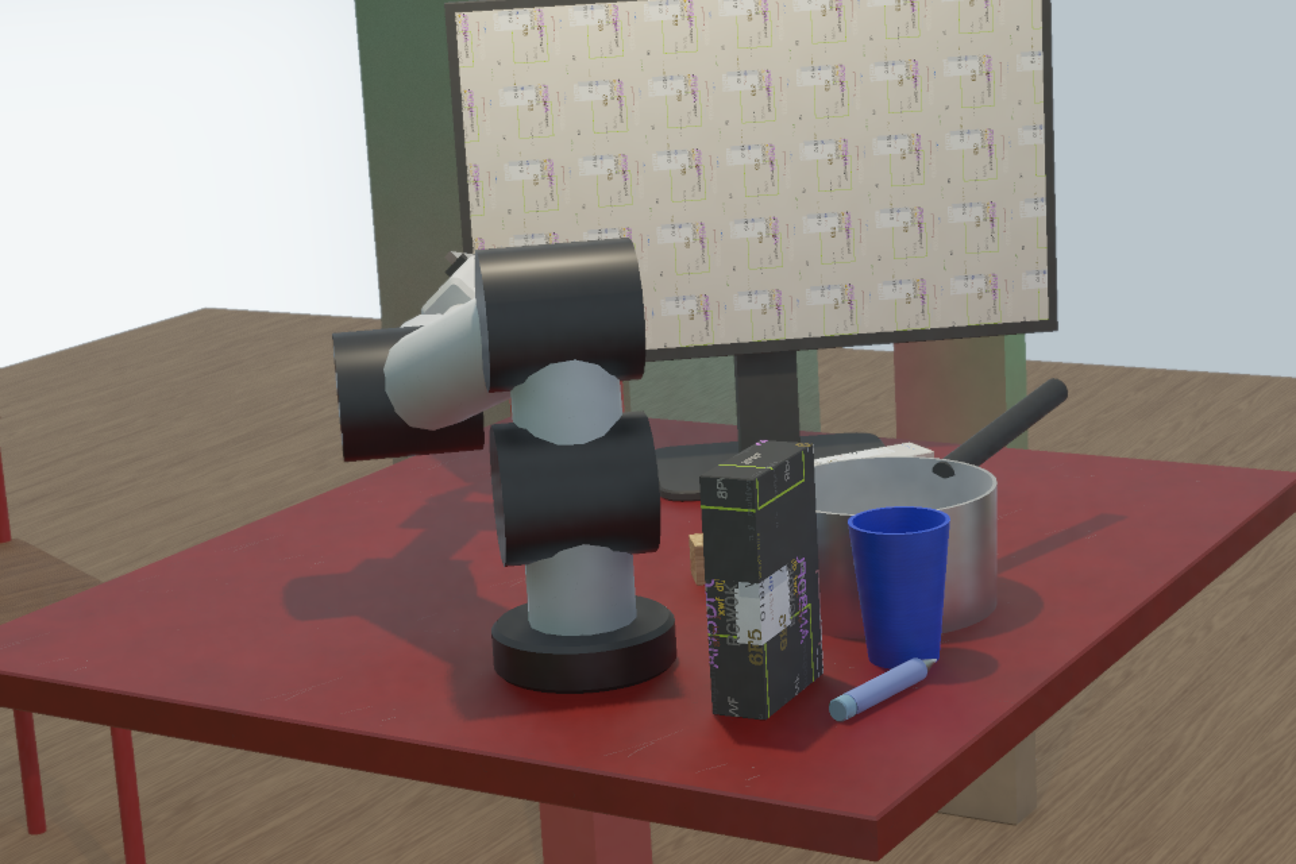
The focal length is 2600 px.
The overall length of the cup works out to 11 cm.
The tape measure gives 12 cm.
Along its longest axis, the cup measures 12 cm.
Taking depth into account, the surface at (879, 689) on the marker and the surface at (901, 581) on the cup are 9 cm apart.
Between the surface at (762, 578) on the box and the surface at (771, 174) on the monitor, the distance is 72 cm.
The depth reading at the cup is 194 cm.
